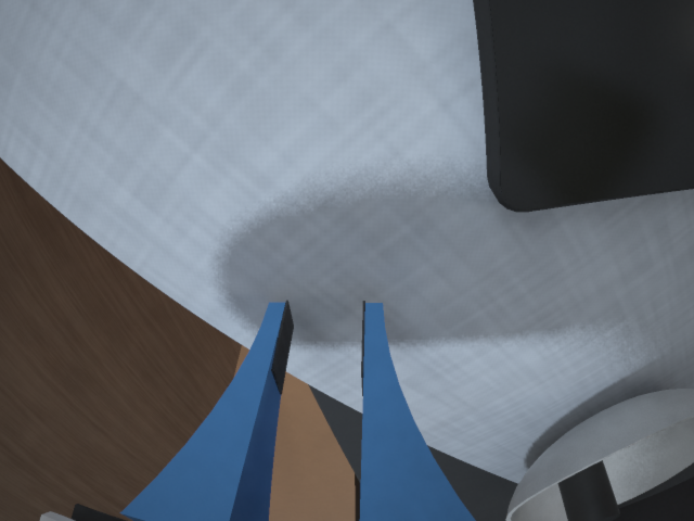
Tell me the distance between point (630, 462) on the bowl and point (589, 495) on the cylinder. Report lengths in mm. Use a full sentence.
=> Measured point to point, point (630, 462) on the bowl and point (589, 495) on the cylinder are 98 mm apart.
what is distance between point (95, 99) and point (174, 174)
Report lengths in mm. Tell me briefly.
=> The 3D distance between point (95, 99) and point (174, 174) comes to 34 mm.
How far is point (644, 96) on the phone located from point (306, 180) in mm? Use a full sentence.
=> Between point (644, 96) on the phone and point (306, 180), the distance is 98 mm.
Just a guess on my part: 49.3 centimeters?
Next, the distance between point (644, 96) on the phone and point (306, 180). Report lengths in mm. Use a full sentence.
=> The direct distance between point (644, 96) on the phone and point (306, 180) works out to 98 mm.
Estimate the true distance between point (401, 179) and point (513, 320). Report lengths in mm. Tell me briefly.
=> As the crow flies, point (401, 179) to point (513, 320) is 75 mm.
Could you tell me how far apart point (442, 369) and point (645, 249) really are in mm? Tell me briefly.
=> Point (442, 369) and point (645, 249) are 97 mm apart.
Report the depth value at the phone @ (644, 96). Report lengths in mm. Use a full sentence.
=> The distance between the lens and the phone @ (644, 96) is 76 mm.
